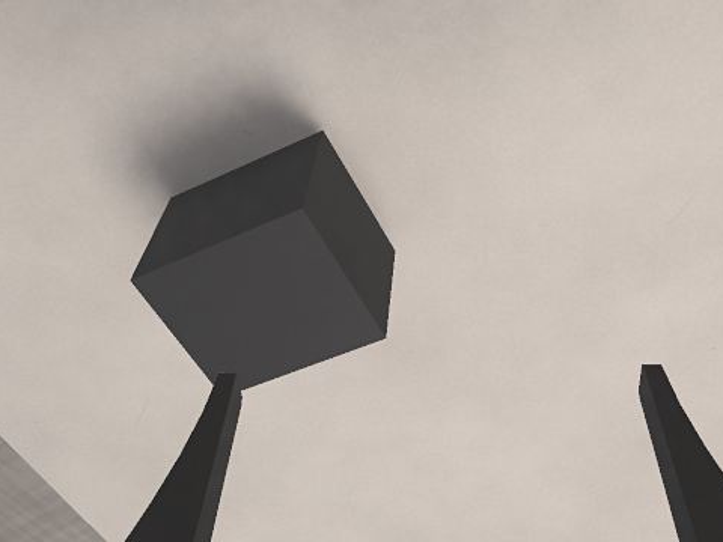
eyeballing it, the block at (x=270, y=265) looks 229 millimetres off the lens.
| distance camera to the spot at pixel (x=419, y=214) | 224 millimetres |
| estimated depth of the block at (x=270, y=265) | 195 millimetres |
